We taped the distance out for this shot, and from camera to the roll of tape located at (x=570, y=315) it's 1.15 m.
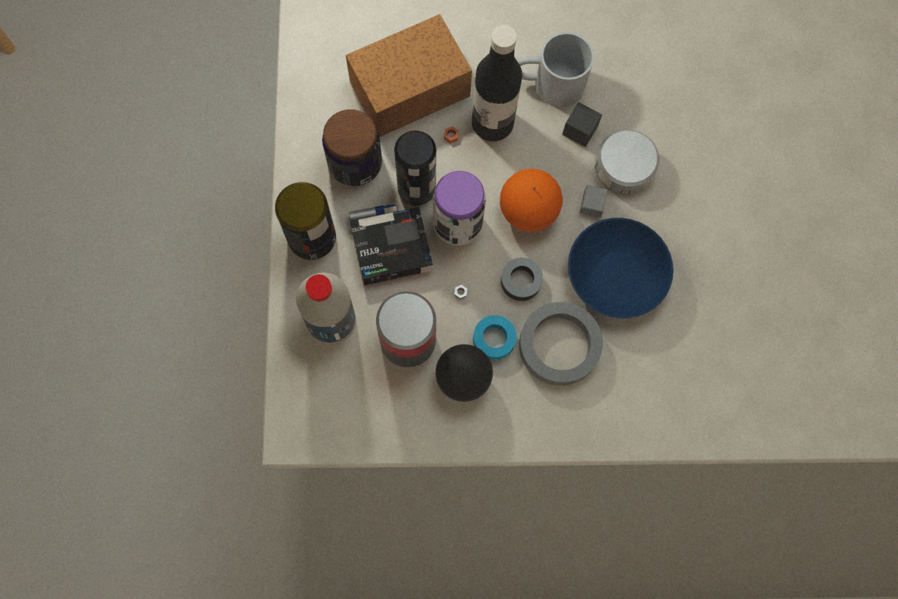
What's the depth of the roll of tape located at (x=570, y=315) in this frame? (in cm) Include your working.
Distance ~ 115.0 cm (as stated)
Answer: 115.0 cm
